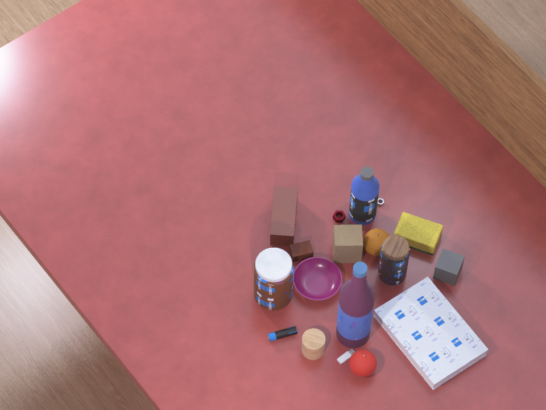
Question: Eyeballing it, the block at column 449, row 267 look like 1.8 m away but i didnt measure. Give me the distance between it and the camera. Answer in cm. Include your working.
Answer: Real size ~ 5.5 cm
Opposite edges: (437, 263), (460, 271)
Size in the image = sqrt((460 - 437)**2 + (271 - 263)**2) = 24 px
Focal length ~ 1660 px
Depth = focal length * real size / size in the image = 1660 * 5.5 / 24 = 380.4 cm
